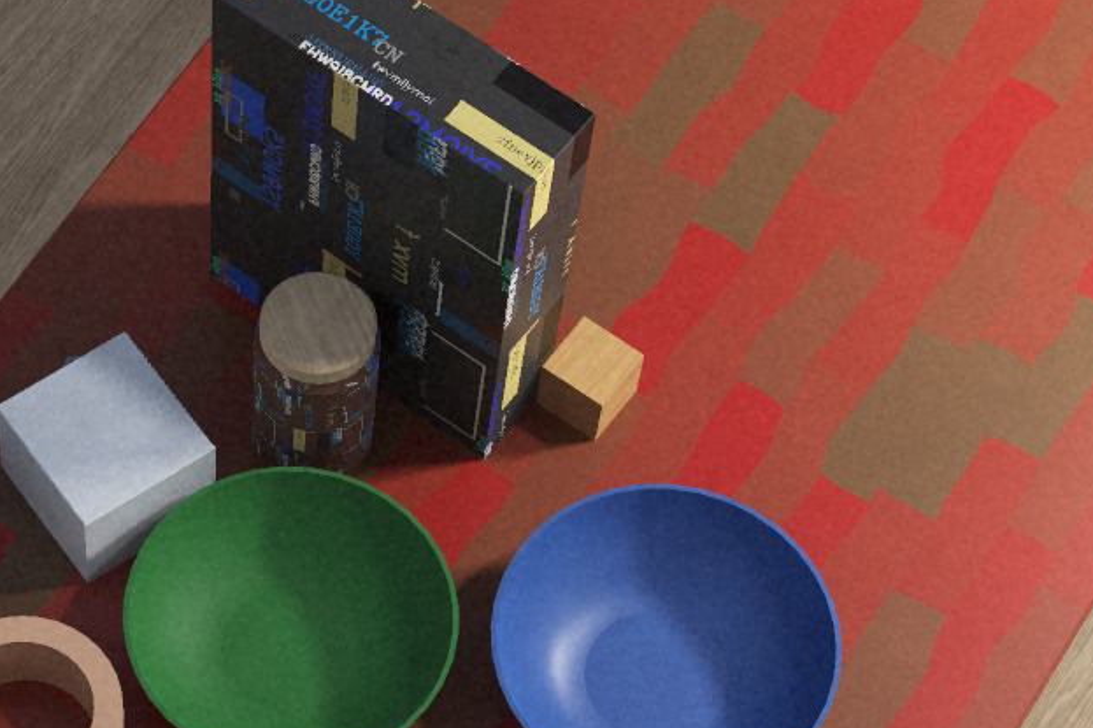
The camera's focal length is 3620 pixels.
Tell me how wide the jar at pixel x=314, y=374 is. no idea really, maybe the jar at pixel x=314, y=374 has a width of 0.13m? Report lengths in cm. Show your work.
Depth ≈ 189.5 cm
Edge pixels: (253, 366), (375, 377)
Size in pixels = √((375 − 253)² + (377 − 366)²) = 122 px
Actual size = depth × size in pixels / focal length = 189.5 × 122 / 3620 = 6.4 cm
